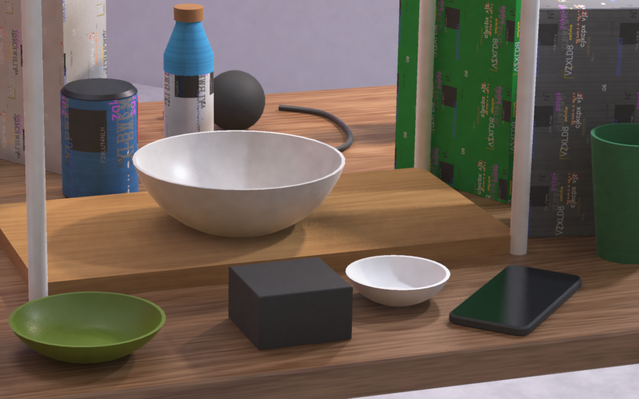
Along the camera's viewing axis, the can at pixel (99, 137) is 6.3 feet out.
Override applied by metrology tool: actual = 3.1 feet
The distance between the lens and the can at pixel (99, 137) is 3.1 feet.
